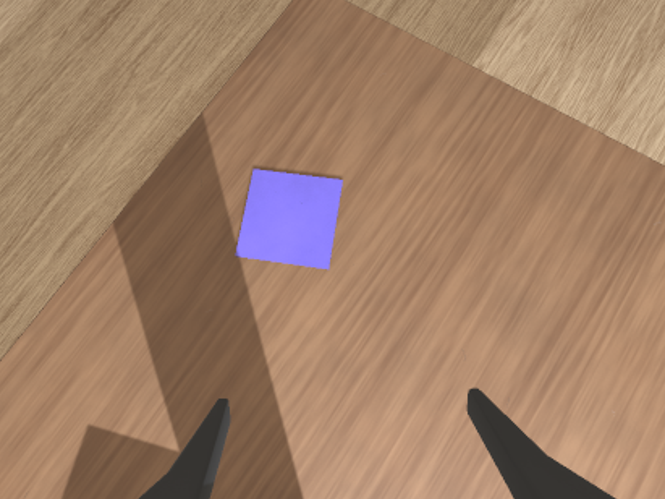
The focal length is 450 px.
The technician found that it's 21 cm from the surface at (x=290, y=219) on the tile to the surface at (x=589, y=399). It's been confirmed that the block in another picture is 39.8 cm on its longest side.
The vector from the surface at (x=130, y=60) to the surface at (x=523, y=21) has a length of 93.8 cm.
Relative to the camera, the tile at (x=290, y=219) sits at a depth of 29.8 cm.
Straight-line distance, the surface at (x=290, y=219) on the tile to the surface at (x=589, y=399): 21 cm.
